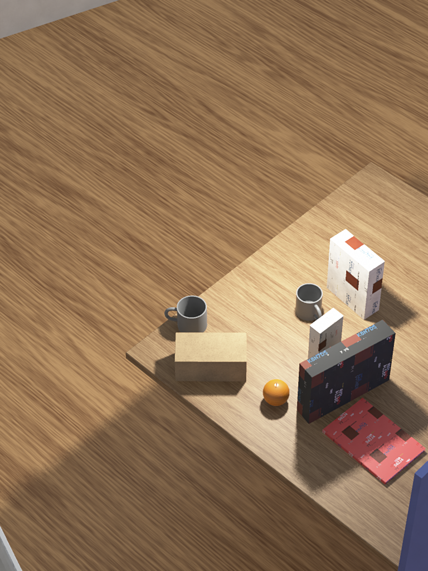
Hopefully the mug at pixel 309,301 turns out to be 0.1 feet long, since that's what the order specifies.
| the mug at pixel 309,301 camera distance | 13.2 feet. |
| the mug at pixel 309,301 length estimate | 0.3 feet. |
